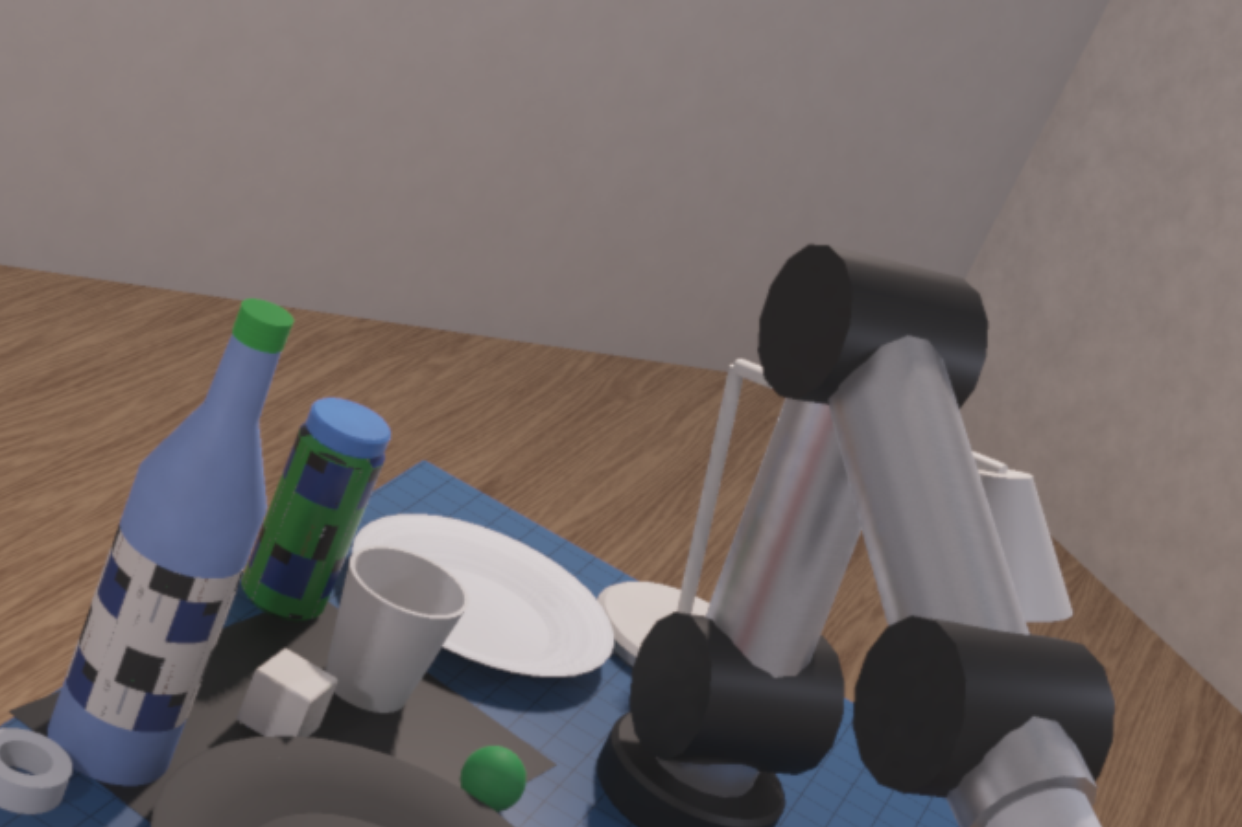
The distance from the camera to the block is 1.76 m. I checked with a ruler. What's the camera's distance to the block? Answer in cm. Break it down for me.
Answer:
Distance from the camera = 176.0 cm (from the question)
So the depth is 176.0 cm.
